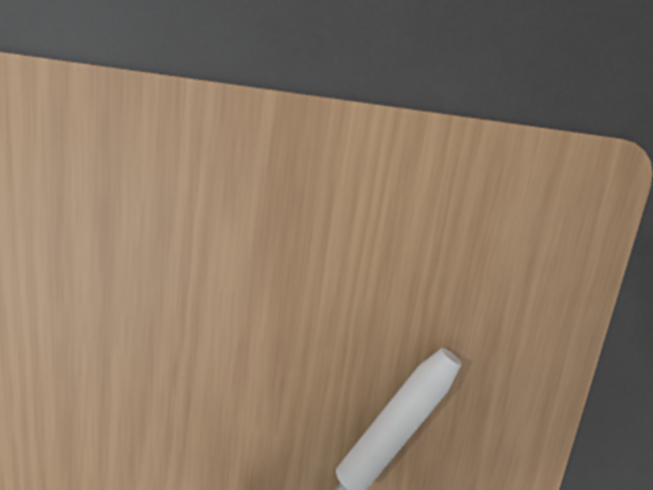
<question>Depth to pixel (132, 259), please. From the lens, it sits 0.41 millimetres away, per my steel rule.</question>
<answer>It looks closer to 128 millimetres, so I'd double-check that 0.41 millimetres.</answer>
